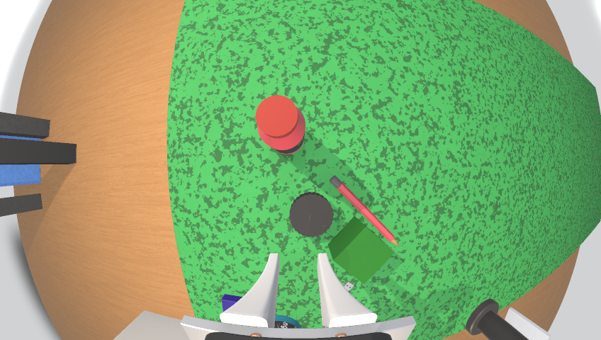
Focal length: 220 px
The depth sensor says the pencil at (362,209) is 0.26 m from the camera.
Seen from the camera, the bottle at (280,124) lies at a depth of 0.15 m.
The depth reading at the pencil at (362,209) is 0.26 m.
